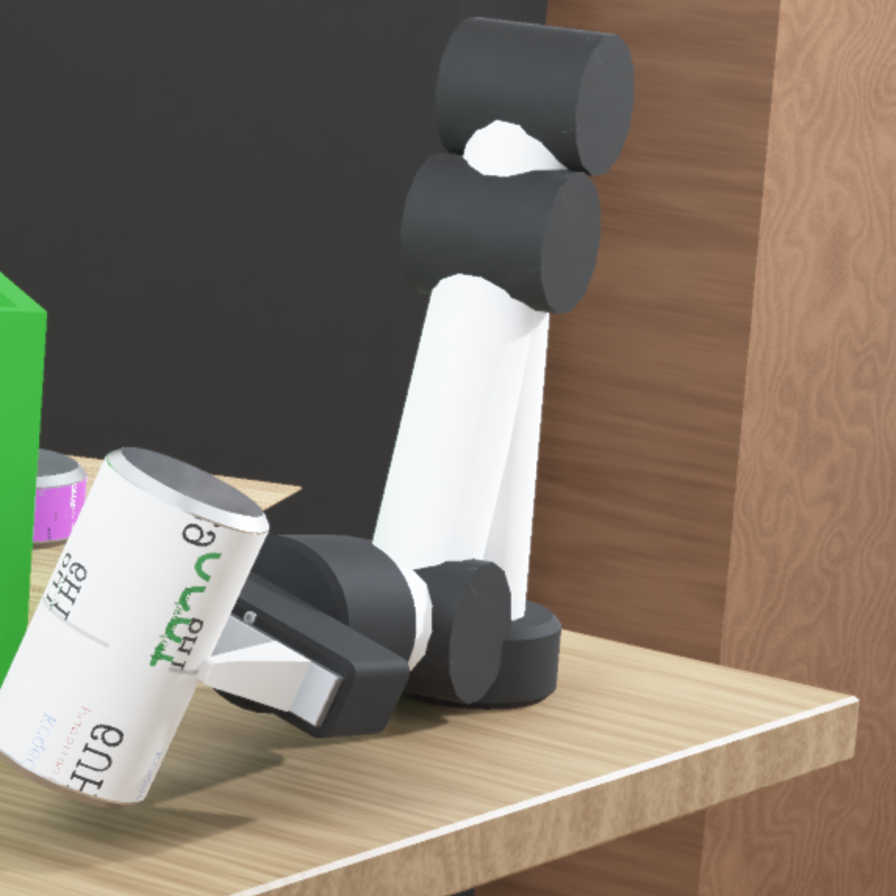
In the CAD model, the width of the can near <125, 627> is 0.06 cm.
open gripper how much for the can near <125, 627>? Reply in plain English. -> About 0.06 m, going by the photo. Is 0.06 cm a typo?
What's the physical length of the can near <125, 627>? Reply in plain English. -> I make the can near <125, 627> about 0.13 m.
